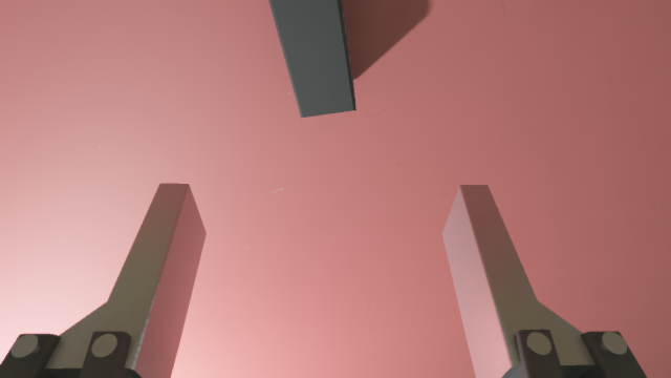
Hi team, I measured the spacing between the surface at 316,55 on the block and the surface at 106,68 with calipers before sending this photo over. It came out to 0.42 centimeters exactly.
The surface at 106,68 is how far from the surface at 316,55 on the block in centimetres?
Roughly 10 centimeters. The 0.42 centimeters figure must have the wrong number or unit.
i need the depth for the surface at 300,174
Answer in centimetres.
24.5 centimeters
